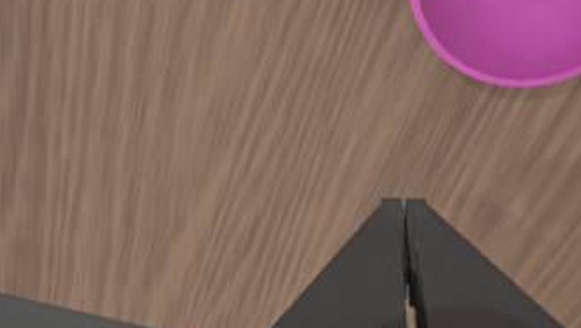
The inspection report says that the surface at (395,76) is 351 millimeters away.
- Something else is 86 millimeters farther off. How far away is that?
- 437 millimeters
